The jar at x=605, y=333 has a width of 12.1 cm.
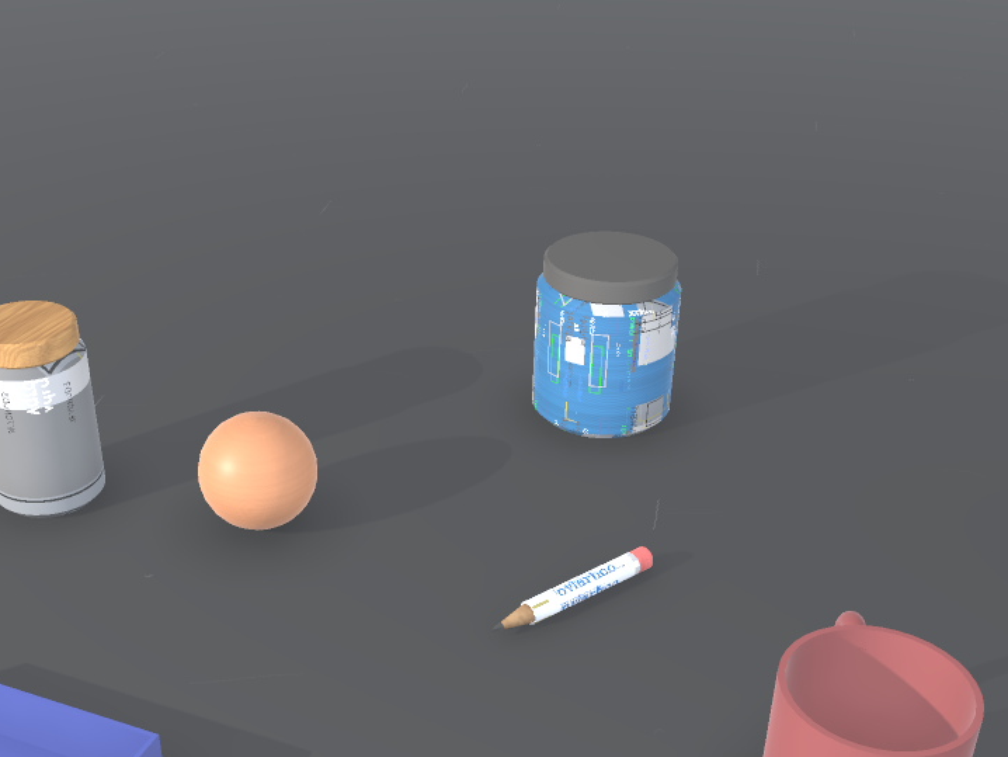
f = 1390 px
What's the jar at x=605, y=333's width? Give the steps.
Physical size = 12.1 cm (your figure)
There's nothing to calculate: the width is 12.1 cm.
